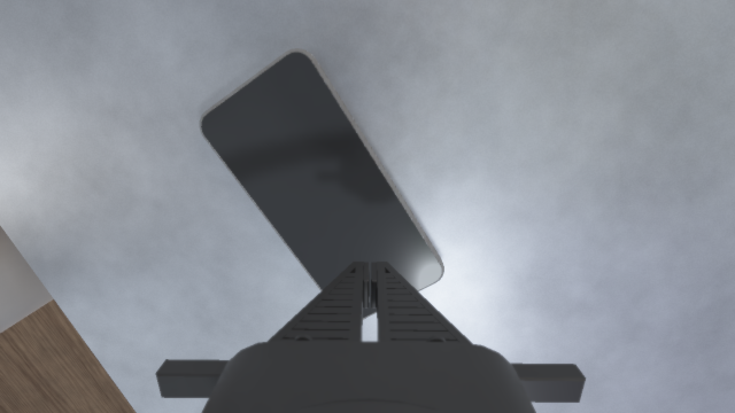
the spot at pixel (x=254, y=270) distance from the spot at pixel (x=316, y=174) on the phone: 3 in.
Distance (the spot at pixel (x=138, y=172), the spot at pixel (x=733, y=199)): 14 in.
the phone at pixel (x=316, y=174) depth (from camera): 8 in.
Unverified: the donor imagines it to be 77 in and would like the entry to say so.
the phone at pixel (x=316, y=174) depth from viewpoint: 8 in.
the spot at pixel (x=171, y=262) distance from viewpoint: 9 in.
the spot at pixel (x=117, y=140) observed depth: 8 in.
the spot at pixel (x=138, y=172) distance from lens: 8 in.
